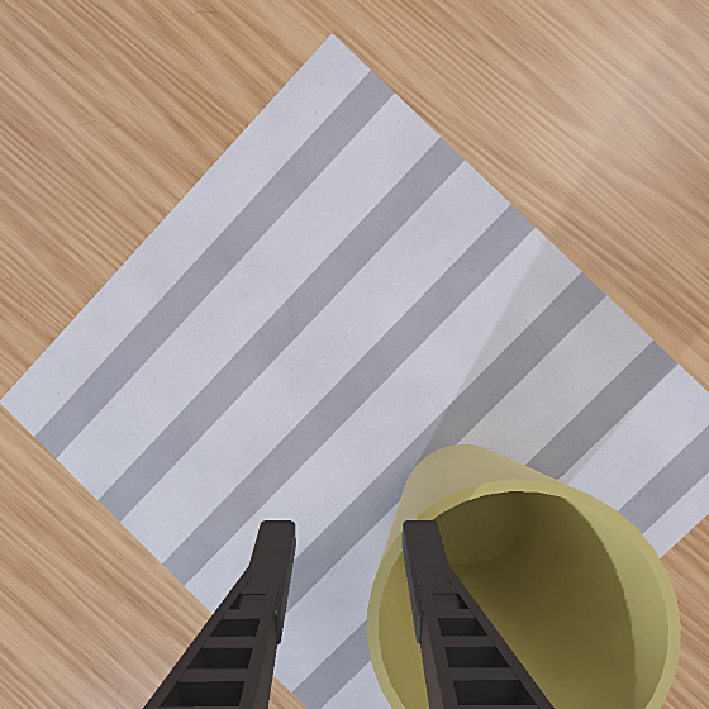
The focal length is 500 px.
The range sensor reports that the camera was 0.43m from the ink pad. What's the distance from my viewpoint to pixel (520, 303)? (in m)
0.214 metres.
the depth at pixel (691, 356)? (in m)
0.212 metres.
